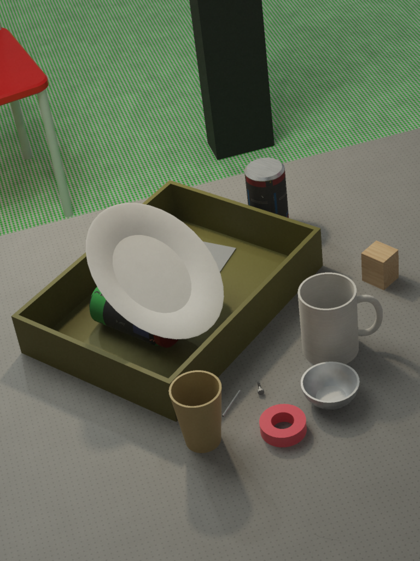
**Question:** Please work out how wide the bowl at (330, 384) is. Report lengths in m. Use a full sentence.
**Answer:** The span of the bowl at (330, 384) from edge to edge is 0.08m.

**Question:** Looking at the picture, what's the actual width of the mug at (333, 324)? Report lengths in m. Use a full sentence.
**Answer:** For the mug at (333, 324), the width is 0.12m.

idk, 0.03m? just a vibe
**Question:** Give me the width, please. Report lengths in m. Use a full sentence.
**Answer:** The width of the mug at (333, 324) is 0.12m.

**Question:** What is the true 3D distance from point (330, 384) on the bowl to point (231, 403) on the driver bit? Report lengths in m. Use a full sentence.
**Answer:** A string stretched from point (330, 384) on the bowl to point (231, 403) on the driver bit would measure 0.14m.

